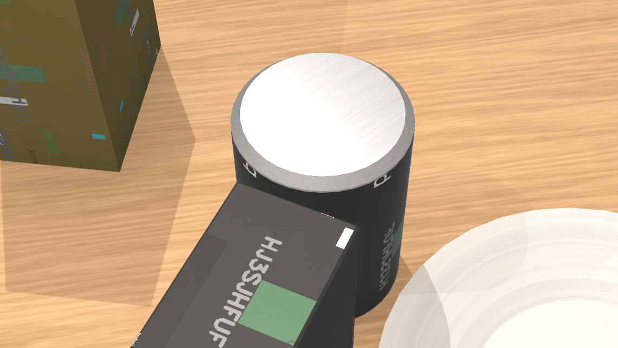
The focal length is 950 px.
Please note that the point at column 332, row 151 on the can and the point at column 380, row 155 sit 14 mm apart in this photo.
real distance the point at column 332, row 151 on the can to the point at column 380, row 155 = 14 mm
